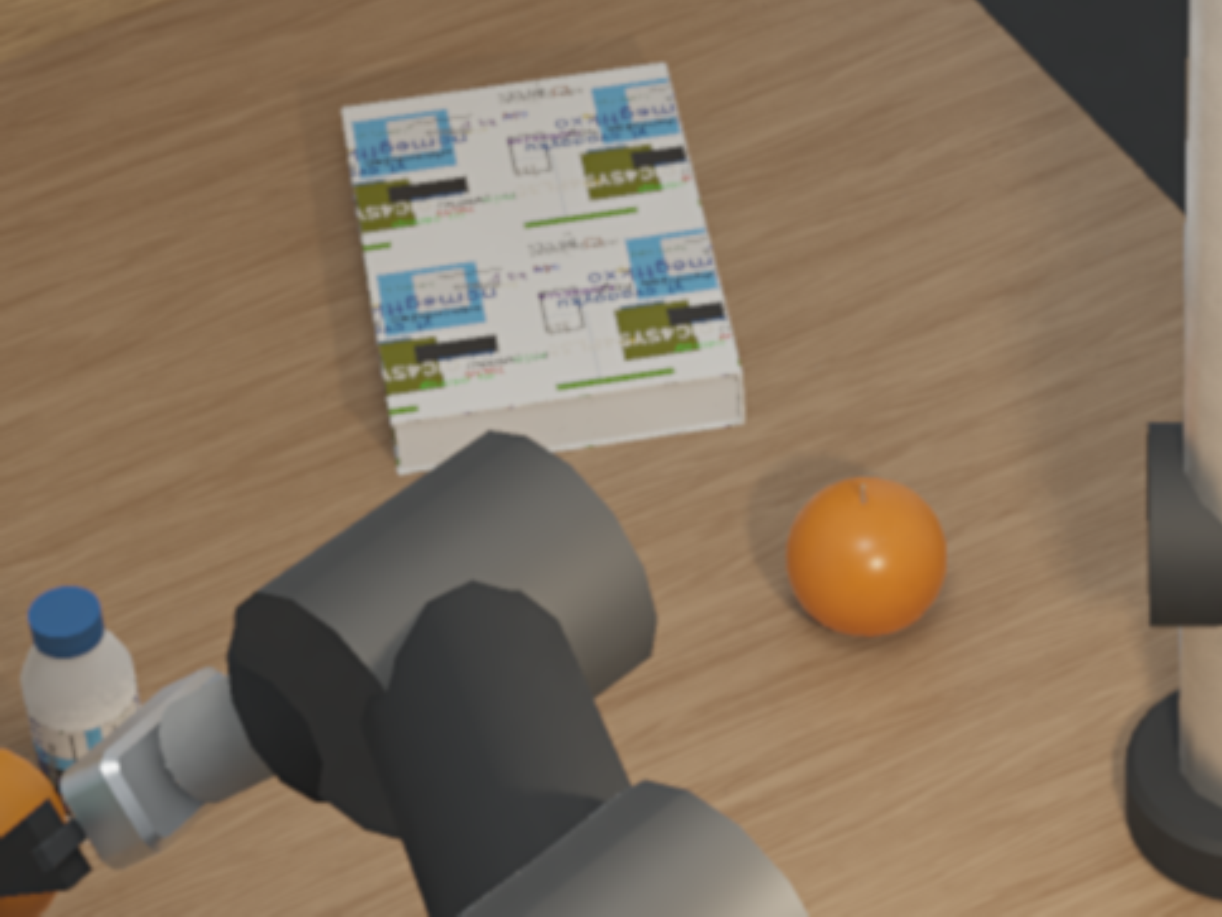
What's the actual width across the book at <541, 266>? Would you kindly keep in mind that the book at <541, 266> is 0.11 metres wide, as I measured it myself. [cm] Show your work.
True size ~ 11.0 cm (as stated)
No estimate is needed, so the answer is 11.0 cm.
